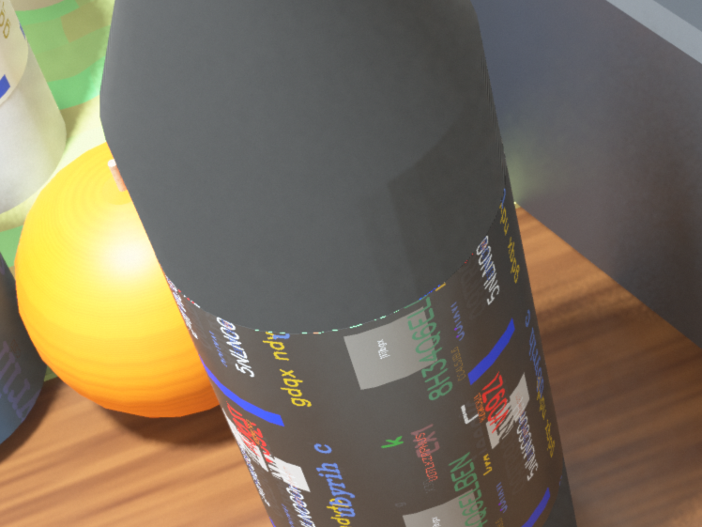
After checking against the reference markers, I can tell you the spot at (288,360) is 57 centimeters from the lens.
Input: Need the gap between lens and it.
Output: 57 centimeters
